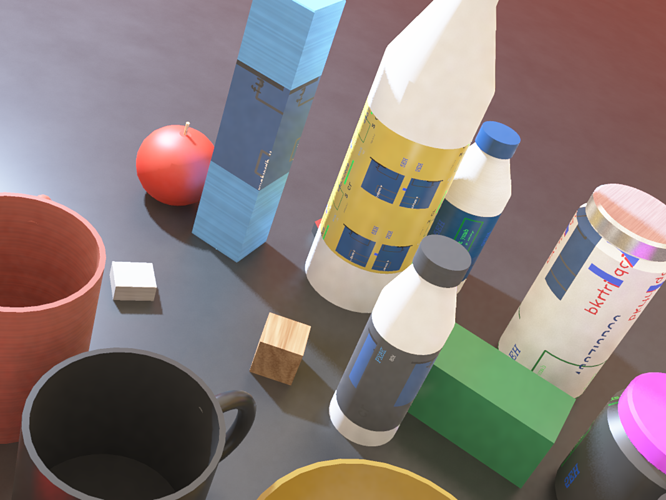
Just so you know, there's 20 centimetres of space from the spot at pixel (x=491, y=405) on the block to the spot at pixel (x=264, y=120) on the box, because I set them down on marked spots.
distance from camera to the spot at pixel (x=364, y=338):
42.2 centimetres.
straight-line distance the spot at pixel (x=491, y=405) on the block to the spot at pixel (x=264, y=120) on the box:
20 centimetres.
